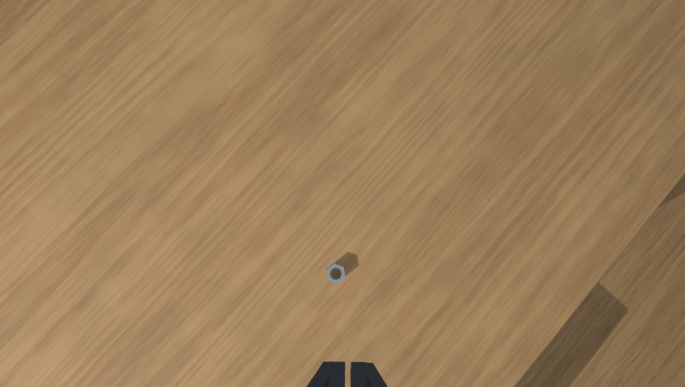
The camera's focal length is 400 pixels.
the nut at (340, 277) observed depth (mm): 361
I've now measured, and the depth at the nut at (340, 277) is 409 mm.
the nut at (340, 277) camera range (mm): 409
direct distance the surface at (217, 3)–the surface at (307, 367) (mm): 400
